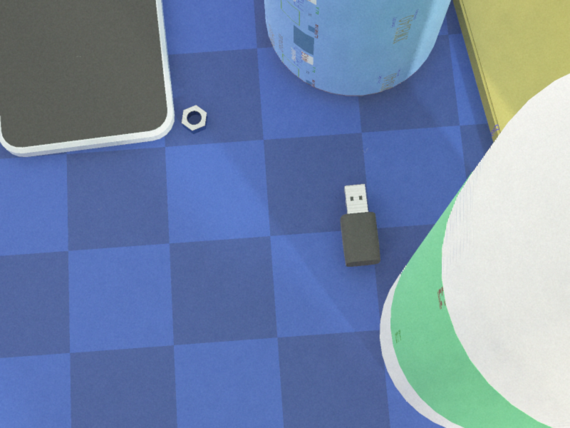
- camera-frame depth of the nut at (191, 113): 36.9 cm
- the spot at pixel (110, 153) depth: 36.9 cm
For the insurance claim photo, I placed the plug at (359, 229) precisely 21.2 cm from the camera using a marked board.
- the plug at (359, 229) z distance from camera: 21.2 cm
